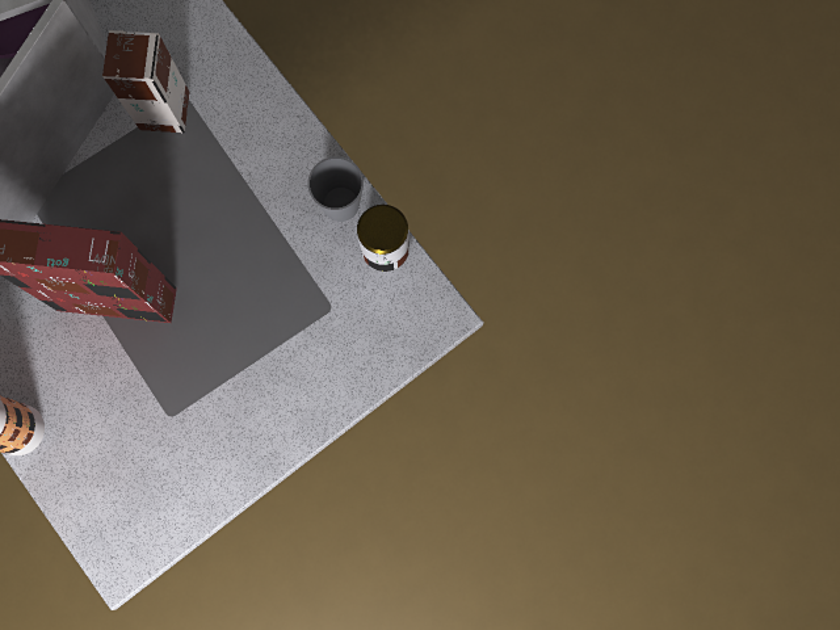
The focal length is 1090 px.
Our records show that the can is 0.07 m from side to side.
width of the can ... 0.07 m
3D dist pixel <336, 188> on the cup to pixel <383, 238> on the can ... 0.17 m
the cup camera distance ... 1.65 m
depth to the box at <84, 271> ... 1.32 m
